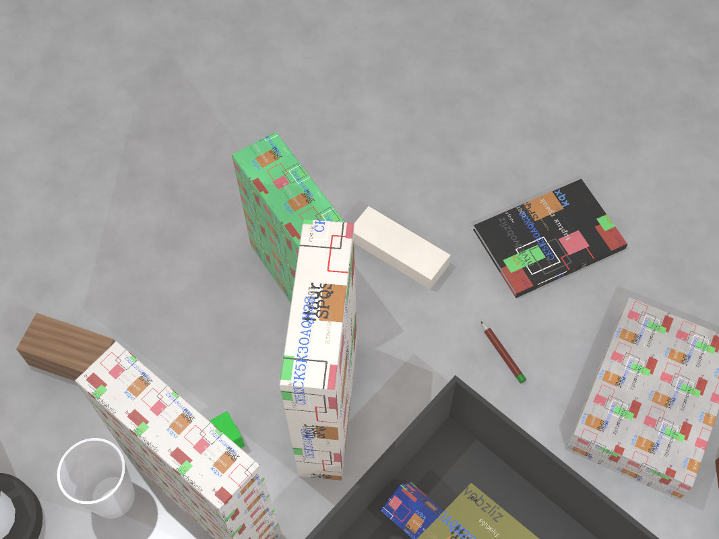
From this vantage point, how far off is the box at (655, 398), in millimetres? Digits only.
1213
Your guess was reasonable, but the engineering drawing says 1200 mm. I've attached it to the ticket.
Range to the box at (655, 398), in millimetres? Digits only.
1200
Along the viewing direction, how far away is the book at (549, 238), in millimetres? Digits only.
1358
